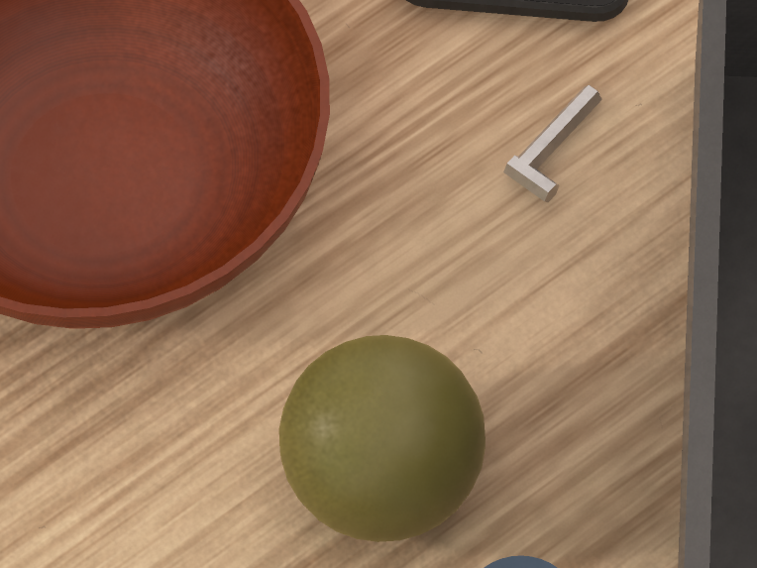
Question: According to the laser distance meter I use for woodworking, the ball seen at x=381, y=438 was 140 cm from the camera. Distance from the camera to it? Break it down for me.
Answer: Depth = 140.0 cm, as given
No estimate is needed, so the answer is 140.0 cm.
